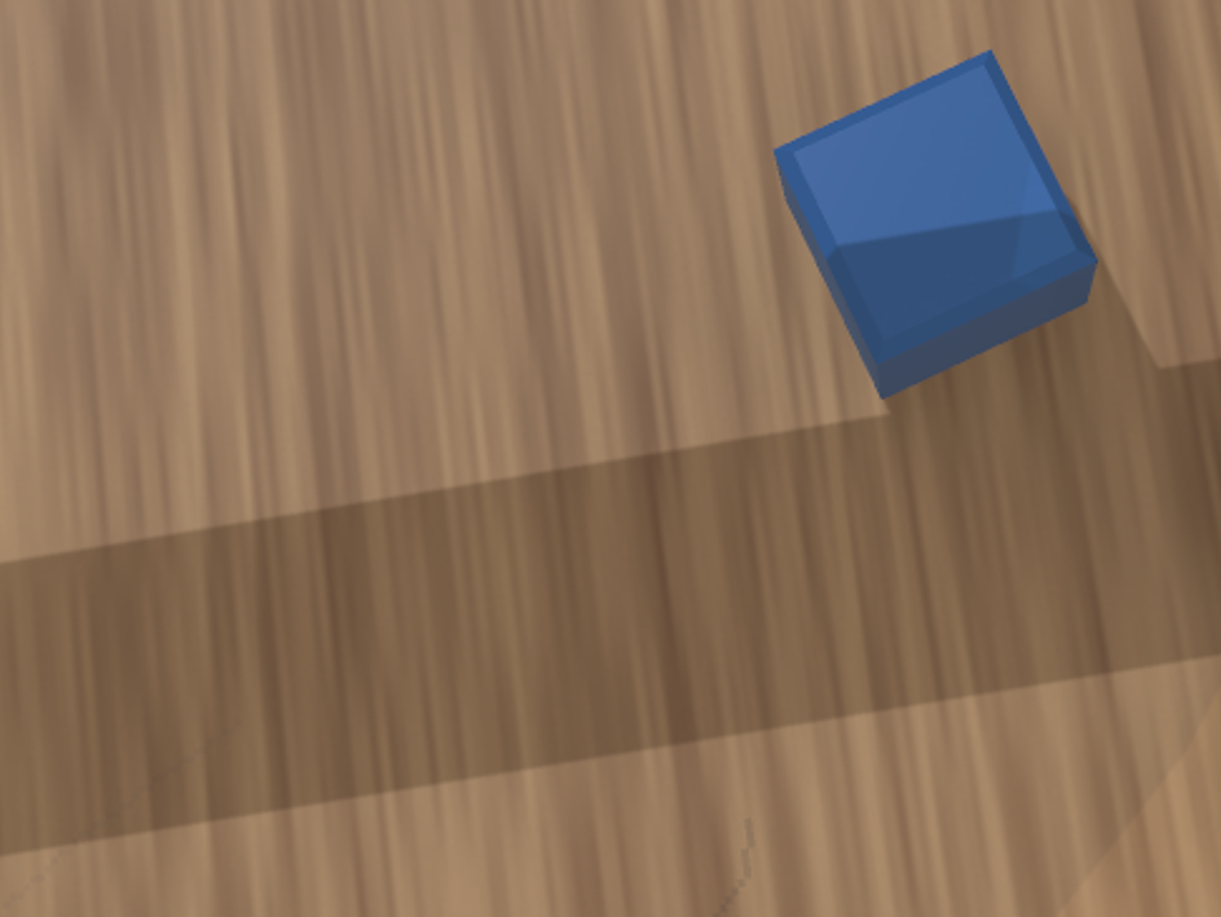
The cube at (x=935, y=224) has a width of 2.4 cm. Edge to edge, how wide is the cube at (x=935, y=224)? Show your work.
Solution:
Actual size = 2.4 cm (given)
There's nothing to calculate: the width is 2.4 cm.
